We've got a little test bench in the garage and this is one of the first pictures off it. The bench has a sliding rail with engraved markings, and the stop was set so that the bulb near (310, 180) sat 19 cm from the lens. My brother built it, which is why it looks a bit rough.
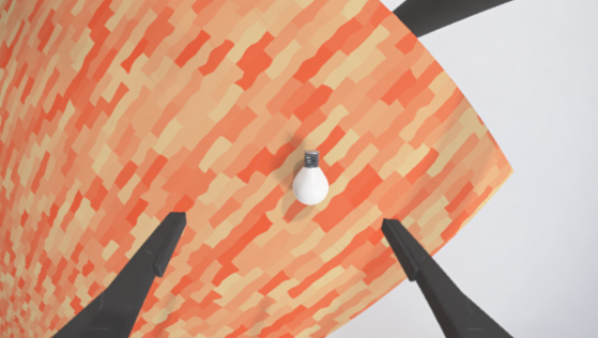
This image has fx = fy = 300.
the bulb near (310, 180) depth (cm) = 19
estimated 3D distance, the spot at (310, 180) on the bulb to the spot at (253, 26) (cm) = 11
